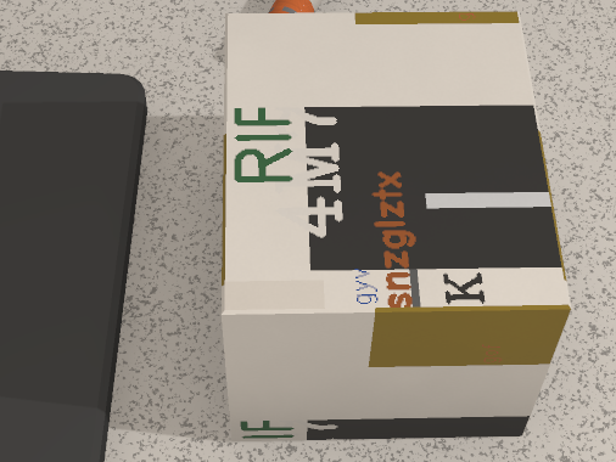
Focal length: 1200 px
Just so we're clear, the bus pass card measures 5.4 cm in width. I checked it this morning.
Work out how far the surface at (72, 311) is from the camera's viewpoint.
34.7 cm
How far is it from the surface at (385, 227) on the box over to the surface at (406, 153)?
2.4 cm
